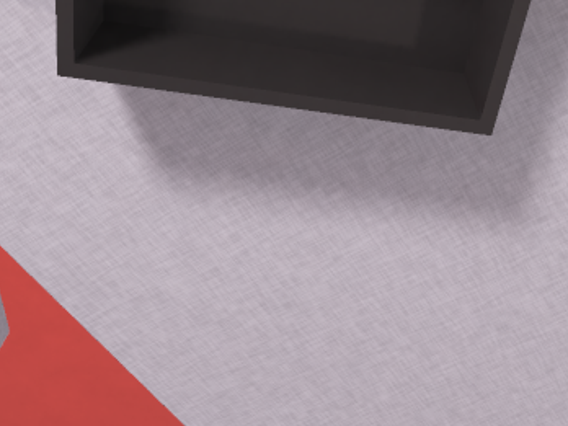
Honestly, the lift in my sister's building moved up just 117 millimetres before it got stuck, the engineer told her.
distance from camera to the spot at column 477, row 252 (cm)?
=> Roughly 51.5 cm.
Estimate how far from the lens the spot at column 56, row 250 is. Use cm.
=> Roughly 52.9 cm.
